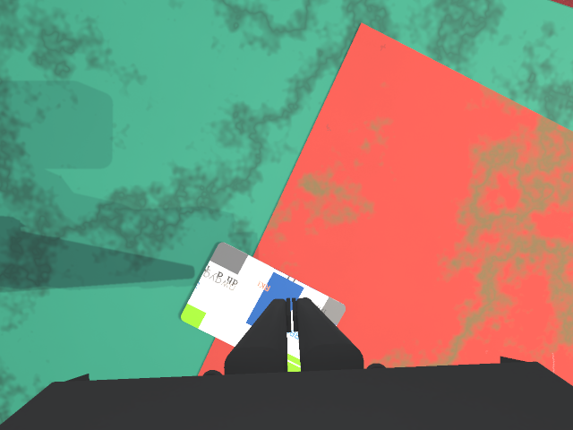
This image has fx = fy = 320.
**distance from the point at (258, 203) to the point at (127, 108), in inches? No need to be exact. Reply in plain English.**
I'd say 4 inches.

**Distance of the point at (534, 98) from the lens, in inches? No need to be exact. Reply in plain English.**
That's 7 inches.

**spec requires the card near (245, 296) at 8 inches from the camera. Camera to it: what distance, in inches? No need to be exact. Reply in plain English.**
7 inches or so.

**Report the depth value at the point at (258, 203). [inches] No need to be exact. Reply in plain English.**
It's about 7 inches away.

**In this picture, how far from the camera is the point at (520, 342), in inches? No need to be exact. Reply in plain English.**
Looks like 8 inches.

